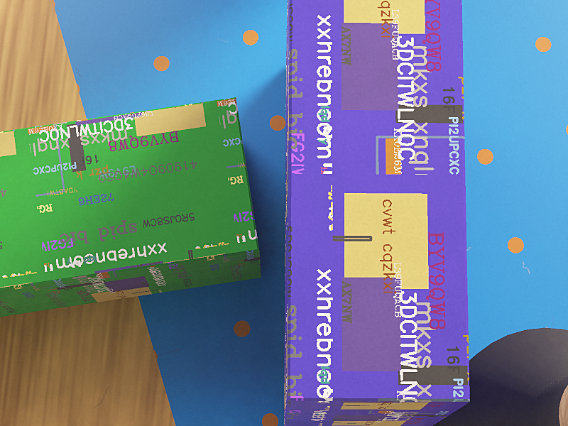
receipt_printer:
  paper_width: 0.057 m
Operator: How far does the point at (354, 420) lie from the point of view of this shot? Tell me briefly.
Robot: The z-distance from the camera to the point at (354, 420) is 0.496 m.
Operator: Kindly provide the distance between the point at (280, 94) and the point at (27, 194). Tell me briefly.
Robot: Straight-line distance, the point at (280, 94) to the point at (27, 194): 0.149 m.
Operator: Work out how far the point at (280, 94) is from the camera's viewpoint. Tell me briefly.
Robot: The point at (280, 94) is at a depth of 0.74 m.
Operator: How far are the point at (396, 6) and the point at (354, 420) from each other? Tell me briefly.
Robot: Going straight from the point at (396, 6) to the point at (354, 420) covers 0.141 m.
